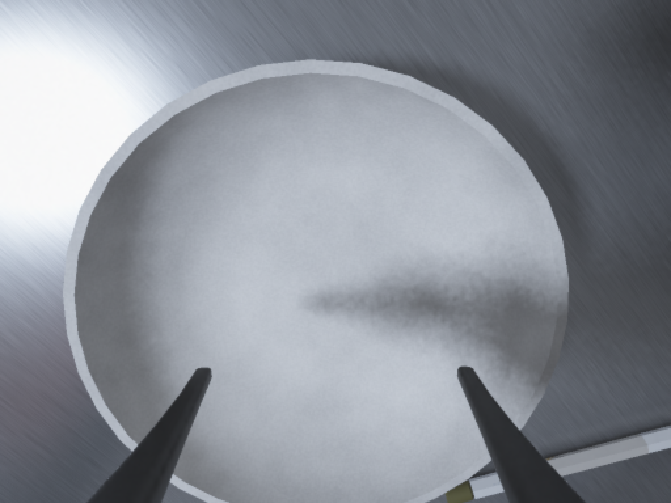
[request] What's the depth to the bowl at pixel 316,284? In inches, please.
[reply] About 6.6 inches
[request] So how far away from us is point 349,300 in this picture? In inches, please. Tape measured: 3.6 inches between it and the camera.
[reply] 3.6 inches
